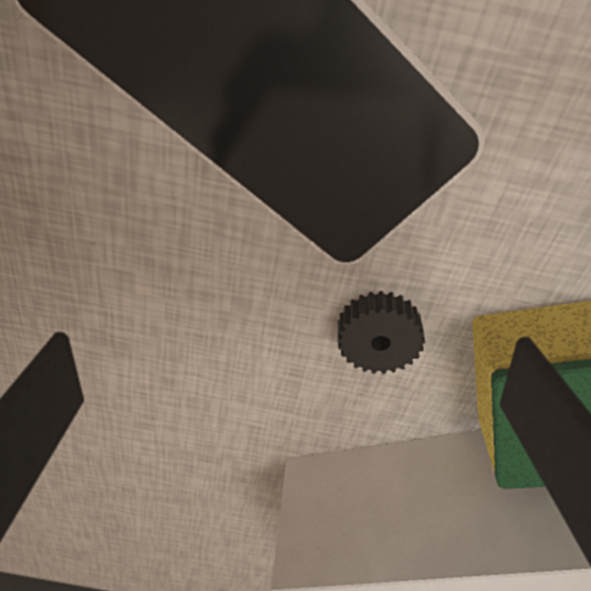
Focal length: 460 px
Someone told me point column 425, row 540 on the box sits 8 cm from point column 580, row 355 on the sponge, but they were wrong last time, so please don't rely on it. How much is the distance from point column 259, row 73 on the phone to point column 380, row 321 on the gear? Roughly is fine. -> approximately 10 cm
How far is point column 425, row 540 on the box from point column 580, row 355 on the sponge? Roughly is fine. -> approximately 10 cm
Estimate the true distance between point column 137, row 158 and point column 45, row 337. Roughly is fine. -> approximately 11 cm
